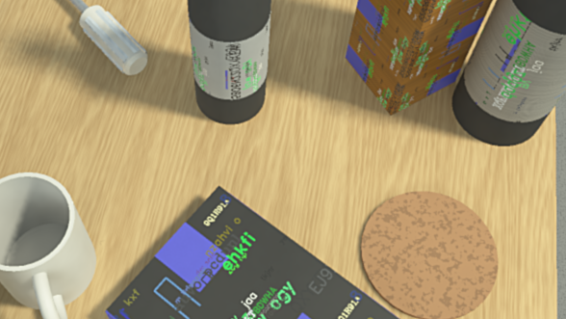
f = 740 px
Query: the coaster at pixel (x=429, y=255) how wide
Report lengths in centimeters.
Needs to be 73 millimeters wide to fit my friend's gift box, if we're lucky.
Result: 10.2
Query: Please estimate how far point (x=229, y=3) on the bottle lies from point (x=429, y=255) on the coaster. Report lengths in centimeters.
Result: 24.5
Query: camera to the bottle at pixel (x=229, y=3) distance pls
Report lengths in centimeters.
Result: 49.5
